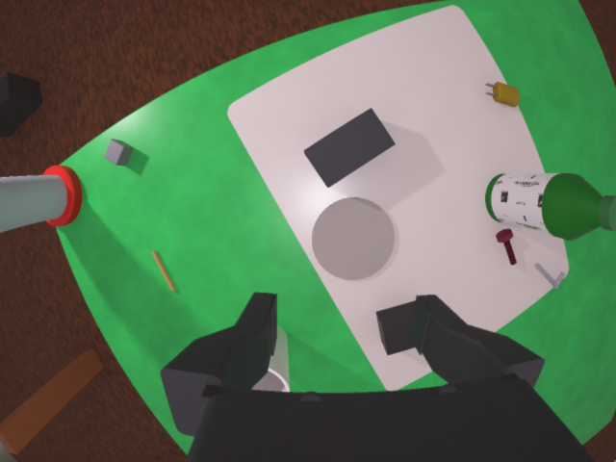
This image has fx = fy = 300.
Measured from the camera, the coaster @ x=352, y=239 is 34.8 centimeters away.
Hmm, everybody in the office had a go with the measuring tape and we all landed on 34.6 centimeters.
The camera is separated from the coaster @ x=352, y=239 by 34.6 centimeters.
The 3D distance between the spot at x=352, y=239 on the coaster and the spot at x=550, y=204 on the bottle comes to 21.9 centimeters.
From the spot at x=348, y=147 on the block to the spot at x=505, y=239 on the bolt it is 23.1 centimeters.
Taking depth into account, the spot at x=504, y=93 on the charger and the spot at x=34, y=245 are 196 centimeters apart.
